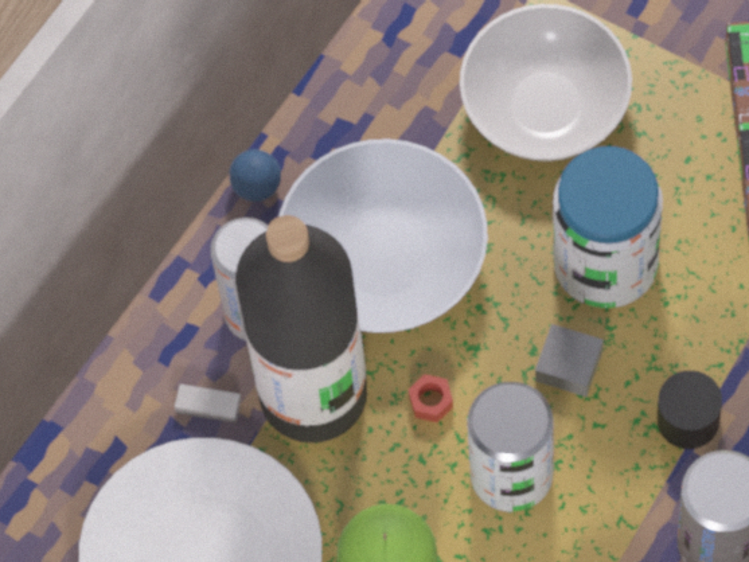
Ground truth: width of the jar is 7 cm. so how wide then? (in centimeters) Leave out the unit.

7

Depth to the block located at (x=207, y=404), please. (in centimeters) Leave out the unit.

247

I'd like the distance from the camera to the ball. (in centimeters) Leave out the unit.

250

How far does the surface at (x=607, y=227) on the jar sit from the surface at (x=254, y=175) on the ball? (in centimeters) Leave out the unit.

26

